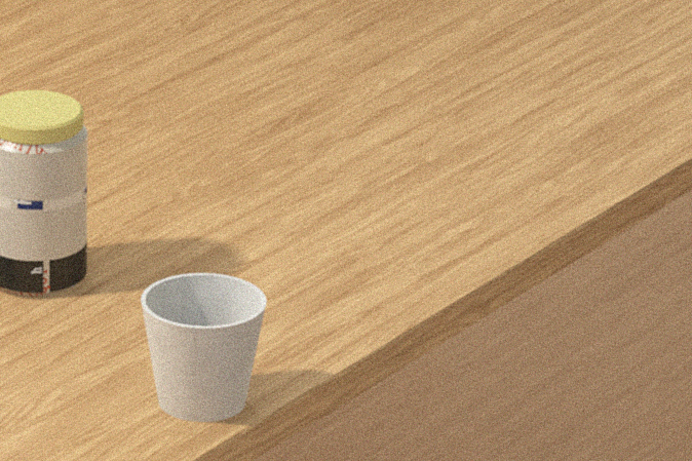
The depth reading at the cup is 305cm.
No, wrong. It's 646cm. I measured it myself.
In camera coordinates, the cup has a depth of 646cm.
